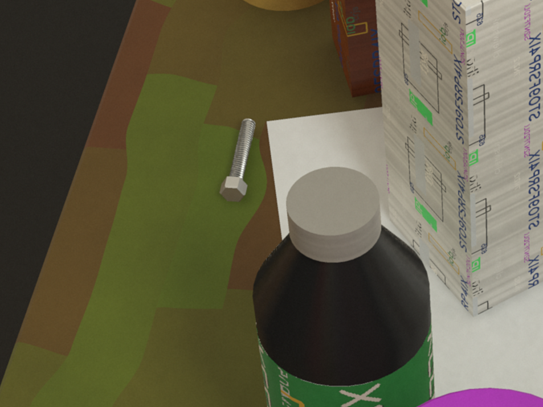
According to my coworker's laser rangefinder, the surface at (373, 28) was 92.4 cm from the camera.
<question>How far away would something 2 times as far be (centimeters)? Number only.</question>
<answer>184.8</answer>
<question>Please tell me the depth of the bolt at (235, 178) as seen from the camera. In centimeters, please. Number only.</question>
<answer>91.2</answer>
